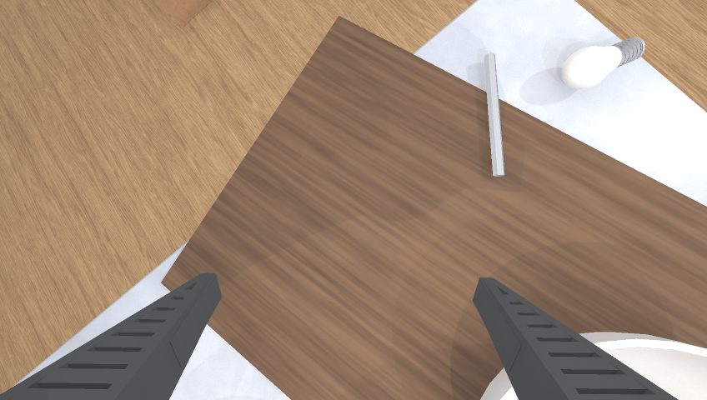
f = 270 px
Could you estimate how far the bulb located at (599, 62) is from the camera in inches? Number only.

6.2

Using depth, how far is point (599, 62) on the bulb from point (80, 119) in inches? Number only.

73.2

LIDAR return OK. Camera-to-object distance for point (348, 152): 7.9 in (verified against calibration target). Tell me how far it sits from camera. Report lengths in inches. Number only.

7.9

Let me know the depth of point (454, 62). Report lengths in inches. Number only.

7.8

